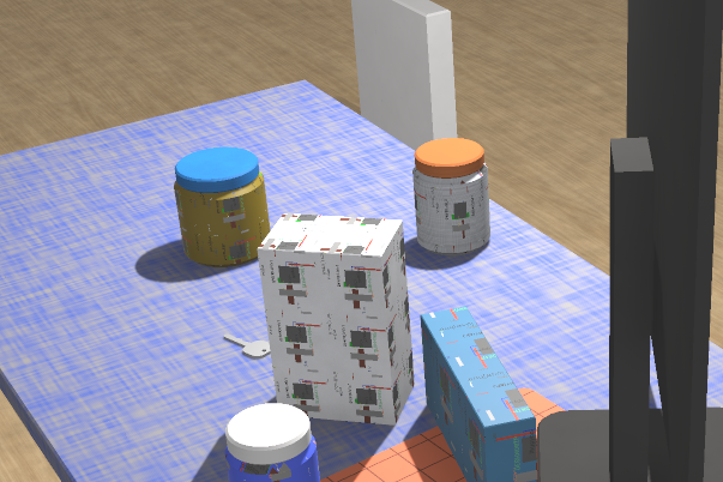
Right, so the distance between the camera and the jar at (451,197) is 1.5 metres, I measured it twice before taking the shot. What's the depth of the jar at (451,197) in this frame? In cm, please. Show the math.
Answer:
Depth = 150.0 cm (from the question)
So the depth is 150.0 cm.
